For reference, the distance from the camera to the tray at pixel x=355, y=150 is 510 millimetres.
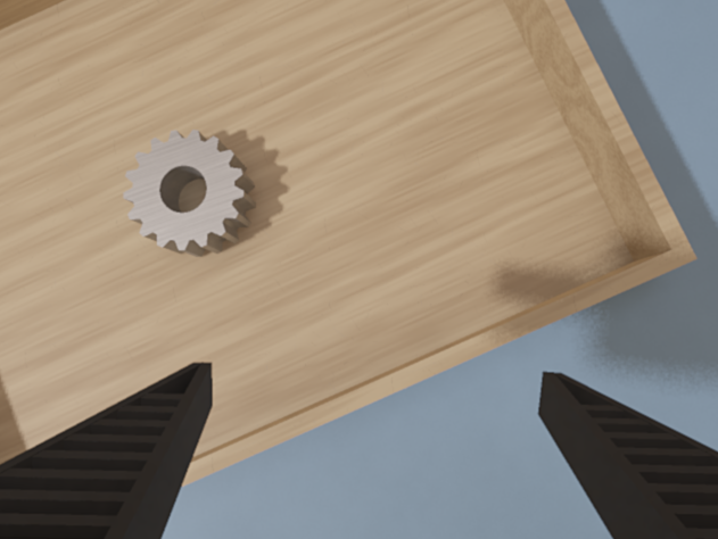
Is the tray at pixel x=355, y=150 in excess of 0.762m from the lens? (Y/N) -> N
